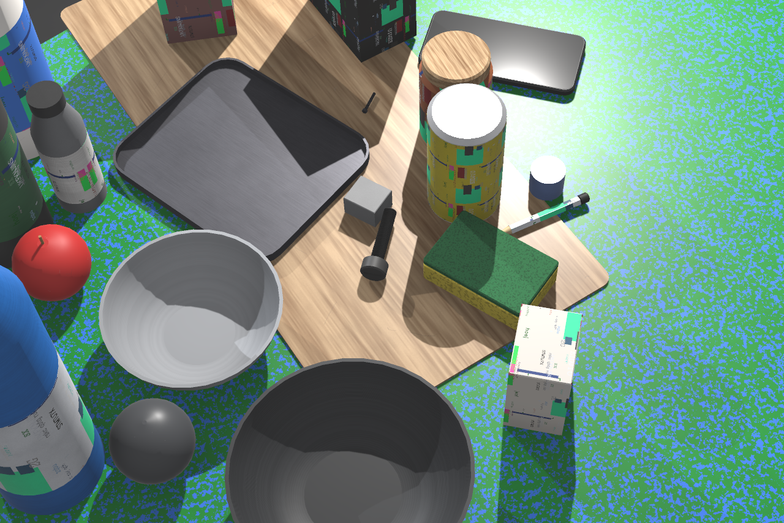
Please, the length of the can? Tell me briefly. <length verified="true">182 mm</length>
182 mm.

